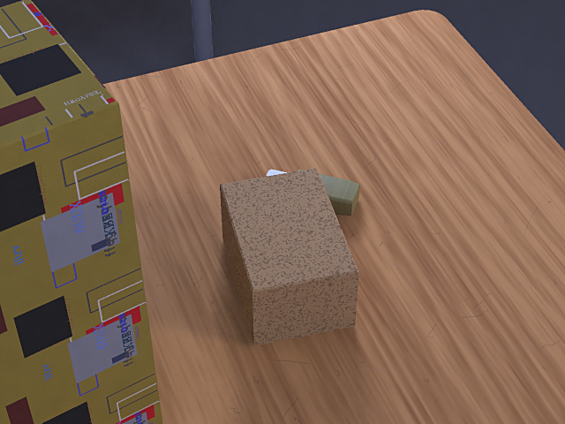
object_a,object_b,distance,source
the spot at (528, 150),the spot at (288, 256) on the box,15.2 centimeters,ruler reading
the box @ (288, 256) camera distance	40.1 centimeters.
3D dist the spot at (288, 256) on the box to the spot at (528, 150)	15.2 centimeters.
